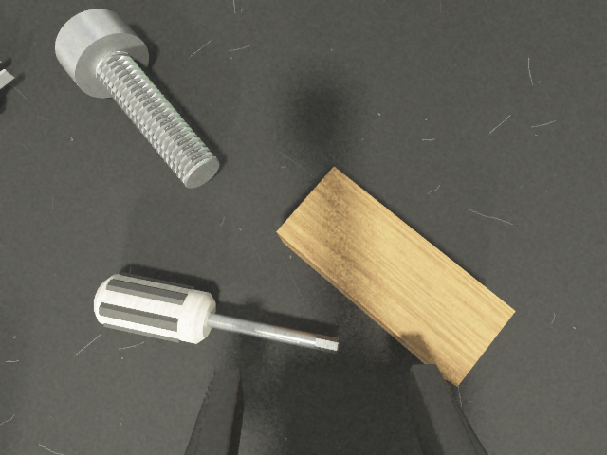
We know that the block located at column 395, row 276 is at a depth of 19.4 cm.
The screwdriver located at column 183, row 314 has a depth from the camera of 20.5 cm.
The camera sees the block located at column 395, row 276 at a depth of 19.4 cm.
